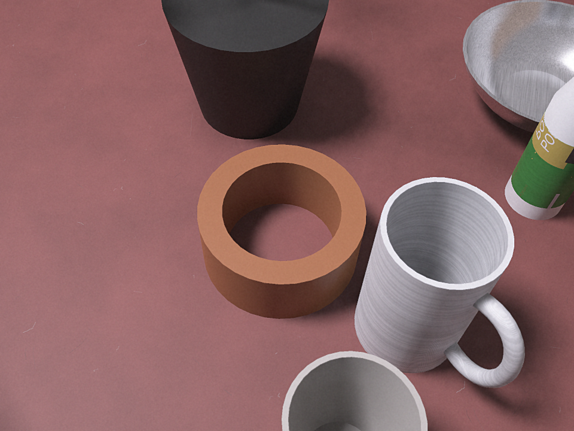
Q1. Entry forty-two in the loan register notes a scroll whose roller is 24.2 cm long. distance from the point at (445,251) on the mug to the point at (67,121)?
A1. 31.2 cm

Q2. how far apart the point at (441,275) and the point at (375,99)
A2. 18.4 cm

